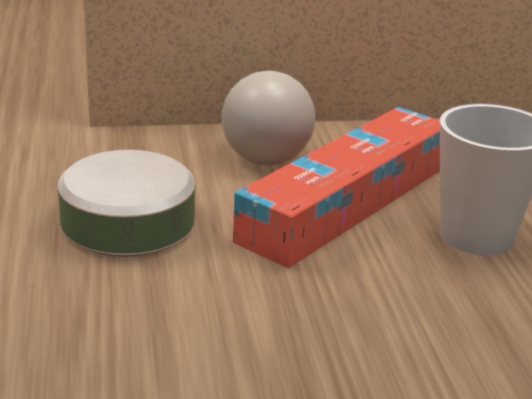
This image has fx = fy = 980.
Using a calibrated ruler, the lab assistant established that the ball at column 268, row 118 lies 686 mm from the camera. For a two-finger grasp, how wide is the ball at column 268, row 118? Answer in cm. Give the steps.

Distance ≈ 68.6 cm (from the question)
Endpoints: (221, 118), (314, 118)
Apparent size = 314 - 221 = 93 px
True size = distance · apparent size / focal length = 68.6 · 93 / 980 = 6.5 cm
